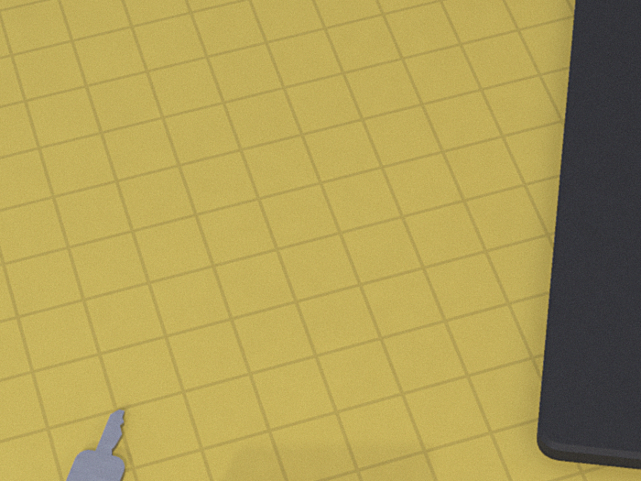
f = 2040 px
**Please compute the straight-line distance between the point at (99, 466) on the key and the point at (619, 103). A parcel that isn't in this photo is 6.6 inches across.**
about 10.9 inches

